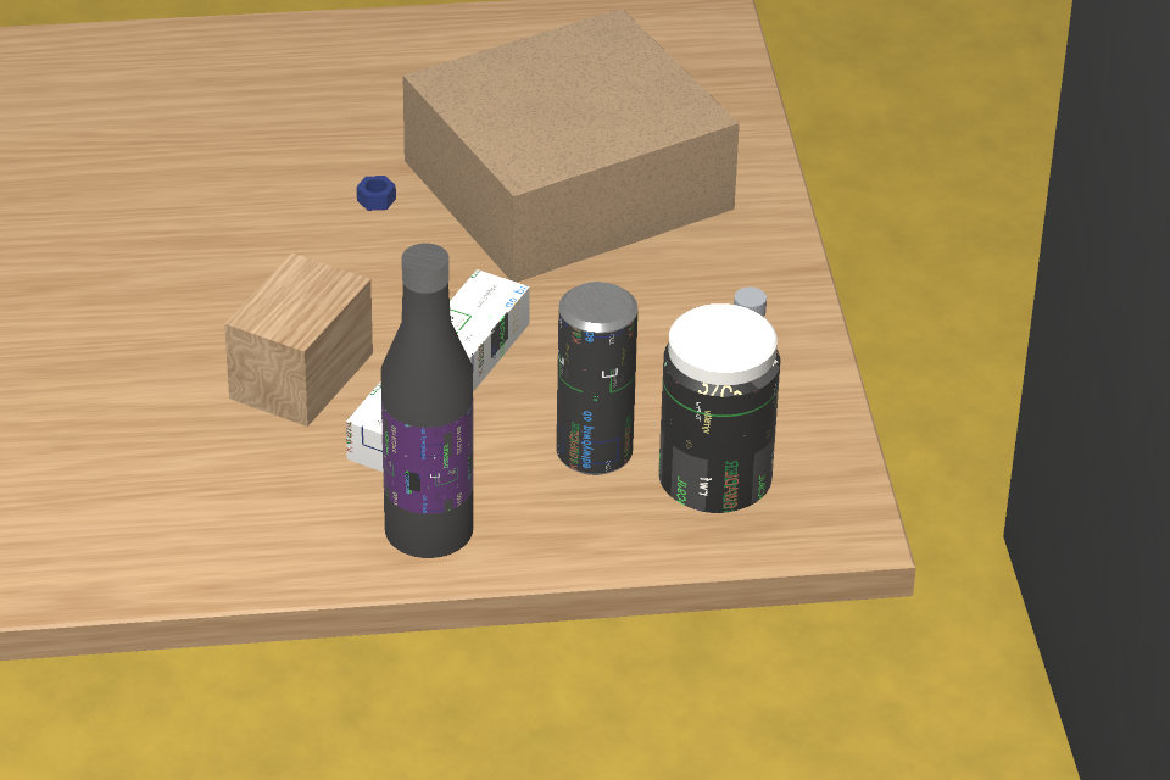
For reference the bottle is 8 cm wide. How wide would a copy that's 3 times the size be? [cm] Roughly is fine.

24

